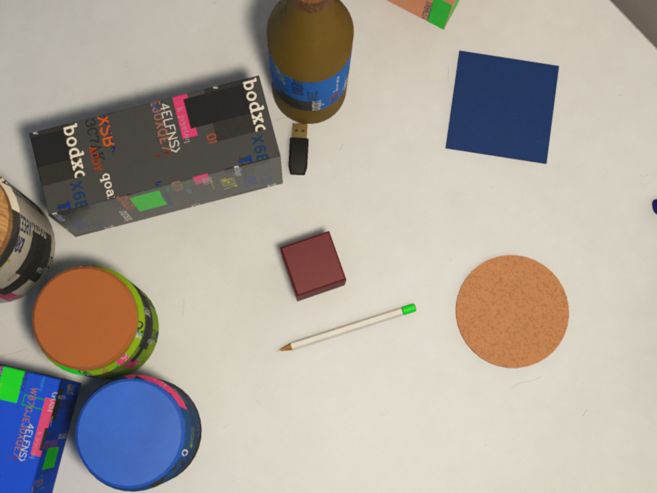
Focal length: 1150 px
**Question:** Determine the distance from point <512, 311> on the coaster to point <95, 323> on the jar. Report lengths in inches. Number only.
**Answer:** 12.7

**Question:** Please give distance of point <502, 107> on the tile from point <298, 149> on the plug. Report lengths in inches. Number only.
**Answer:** 6.6

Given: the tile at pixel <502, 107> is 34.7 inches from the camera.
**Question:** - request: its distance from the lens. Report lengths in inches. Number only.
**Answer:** 34.7

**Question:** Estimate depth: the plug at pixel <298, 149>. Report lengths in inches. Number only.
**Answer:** 34.1

